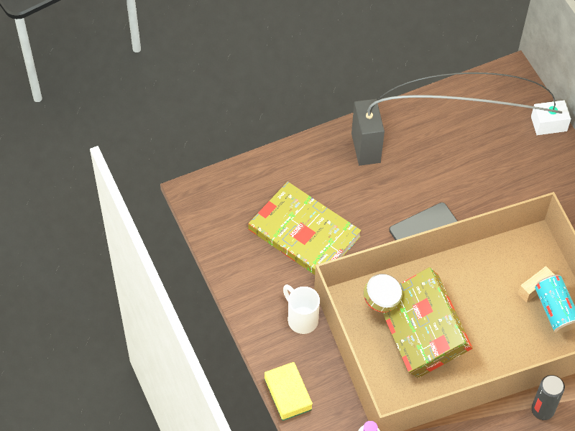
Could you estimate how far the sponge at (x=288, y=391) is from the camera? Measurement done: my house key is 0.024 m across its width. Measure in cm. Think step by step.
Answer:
Actual span ≈ 7.6 cm
Endpoints: (272, 398), (303, 384)
Span in the image = √((303 - 272)² + (398 - 384)²) = 34 px
Focal length ≈ 1440 px
Depth = focal length · actual span / span in the image = 1440 · 7.6 / 34 = 321.9 cm
